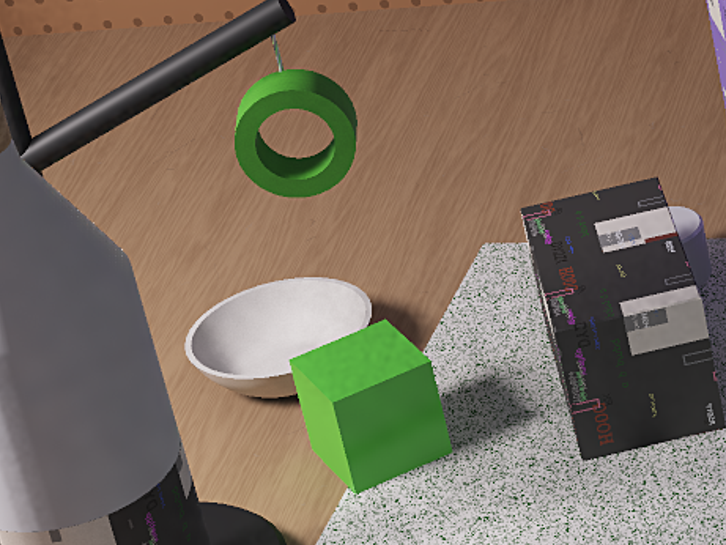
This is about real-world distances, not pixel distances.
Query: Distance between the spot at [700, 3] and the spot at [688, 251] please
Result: About 0.32 meters
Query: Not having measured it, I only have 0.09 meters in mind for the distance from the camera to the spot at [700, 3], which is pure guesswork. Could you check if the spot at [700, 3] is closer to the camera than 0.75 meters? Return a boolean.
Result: False
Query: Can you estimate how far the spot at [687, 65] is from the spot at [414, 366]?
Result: About 0.39 meters
